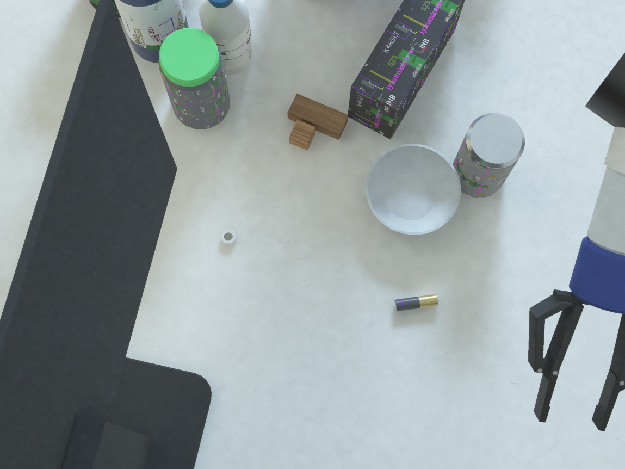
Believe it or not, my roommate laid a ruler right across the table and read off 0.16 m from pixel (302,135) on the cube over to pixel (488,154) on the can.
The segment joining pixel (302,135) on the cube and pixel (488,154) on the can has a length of 0.16 m.
